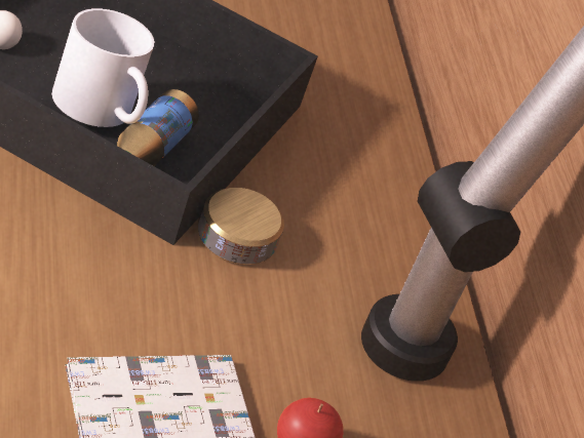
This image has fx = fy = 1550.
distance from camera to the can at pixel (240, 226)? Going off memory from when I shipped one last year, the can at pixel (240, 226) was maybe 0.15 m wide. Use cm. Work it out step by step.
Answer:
Real size ≈ 8.2 cm
Endpoints: (202, 213), (279, 239)
Size in pixels = √((279 - 202)² + (239 - 213)²) = 81 px
Distance = focal length × real size / size in pixels = 1550 × 8.2 / 81 = 156.9 cm
